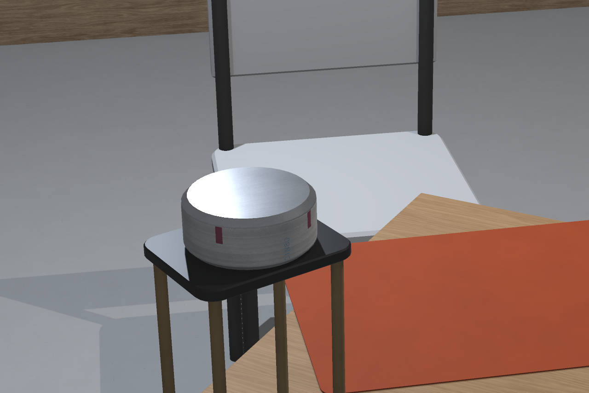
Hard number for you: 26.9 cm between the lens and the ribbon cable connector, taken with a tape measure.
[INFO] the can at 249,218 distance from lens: 87.6 cm
